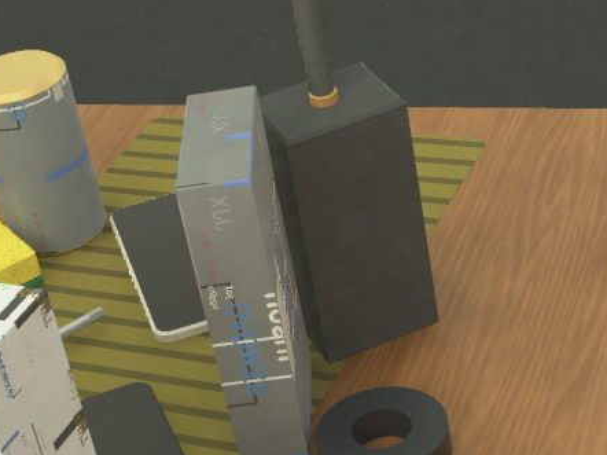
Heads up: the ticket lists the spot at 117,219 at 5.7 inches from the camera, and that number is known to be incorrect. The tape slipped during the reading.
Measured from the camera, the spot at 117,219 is 45.8 inches away.
